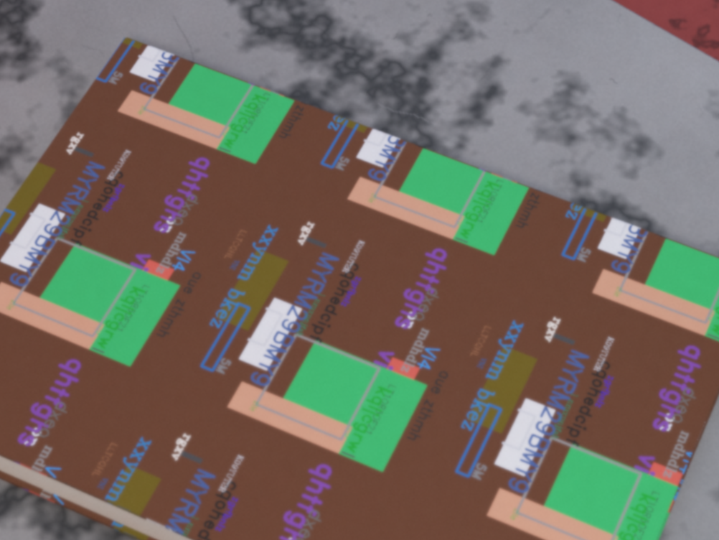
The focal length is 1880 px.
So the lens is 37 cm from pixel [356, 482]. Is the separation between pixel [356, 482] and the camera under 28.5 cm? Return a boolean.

false

